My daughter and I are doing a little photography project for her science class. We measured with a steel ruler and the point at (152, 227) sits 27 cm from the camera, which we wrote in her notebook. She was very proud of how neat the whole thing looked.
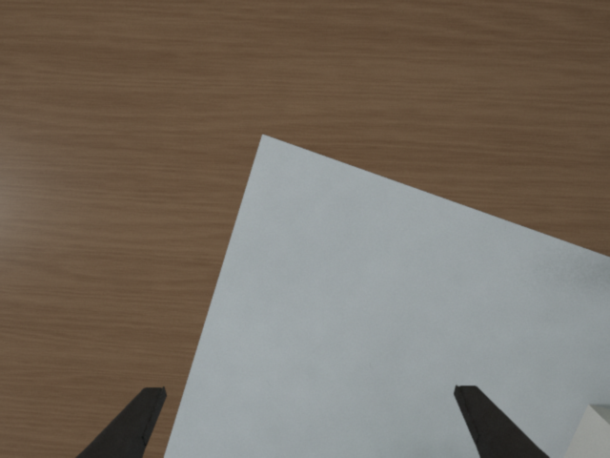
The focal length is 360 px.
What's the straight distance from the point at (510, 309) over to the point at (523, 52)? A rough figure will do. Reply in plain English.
The point at (510, 309) and the point at (523, 52) are 18 cm apart.
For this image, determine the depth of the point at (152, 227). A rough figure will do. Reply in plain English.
The camera is separated from the point at (152, 227) by 27 cm.
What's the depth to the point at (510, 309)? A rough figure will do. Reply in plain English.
In camera coordinates, the point at (510, 309) has a depth of 27 cm.
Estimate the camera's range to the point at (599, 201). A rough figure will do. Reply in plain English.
The camera depth at the point at (599, 201) is 25 cm.
